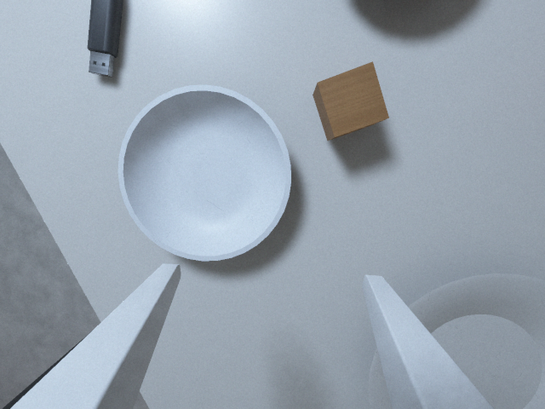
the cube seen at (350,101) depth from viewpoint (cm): 14.7
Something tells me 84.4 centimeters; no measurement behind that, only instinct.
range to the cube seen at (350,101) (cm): 14.7
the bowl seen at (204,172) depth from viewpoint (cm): 18
